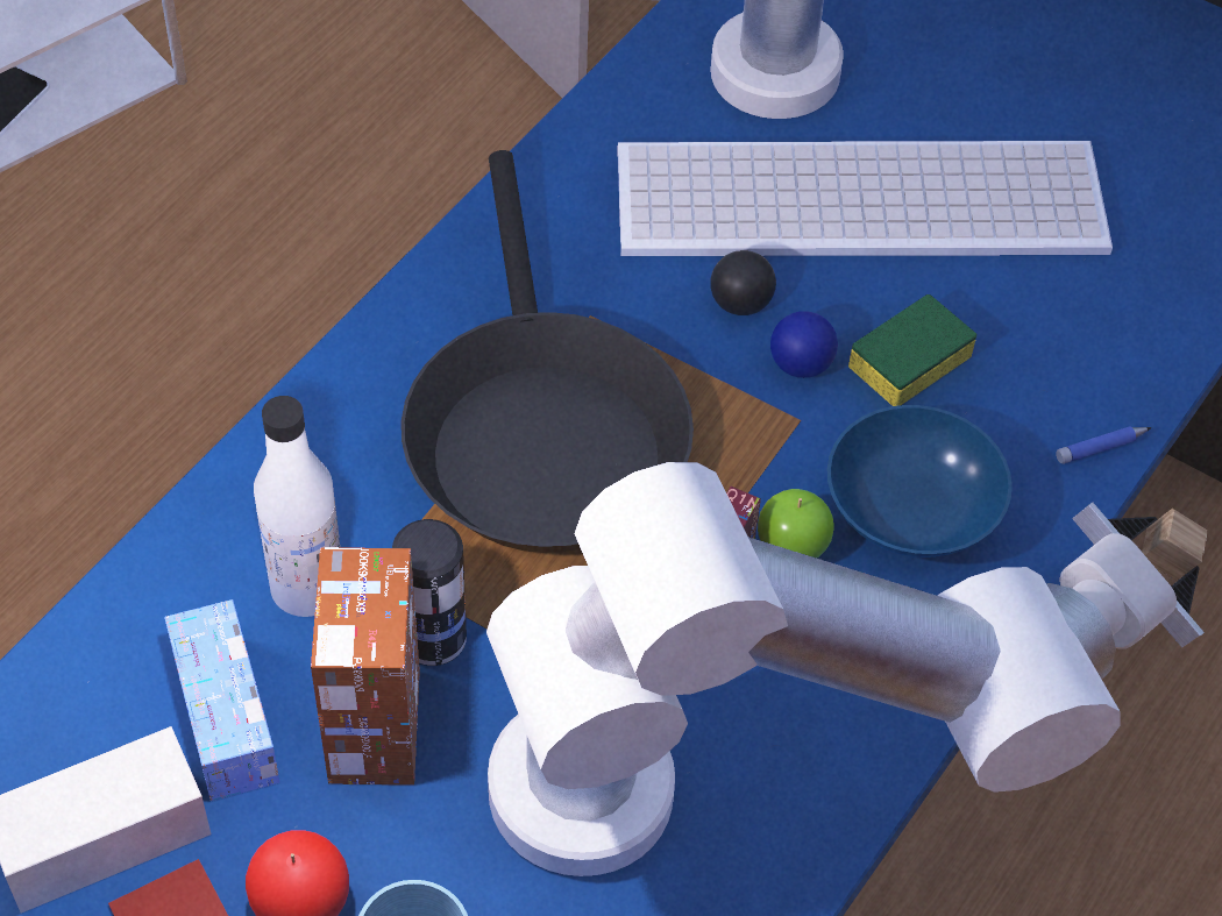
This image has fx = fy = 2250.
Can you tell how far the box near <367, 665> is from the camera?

~1.57 meters

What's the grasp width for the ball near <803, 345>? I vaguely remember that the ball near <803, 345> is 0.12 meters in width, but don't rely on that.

~0.06 meters

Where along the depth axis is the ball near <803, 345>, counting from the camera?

~1.88 meters

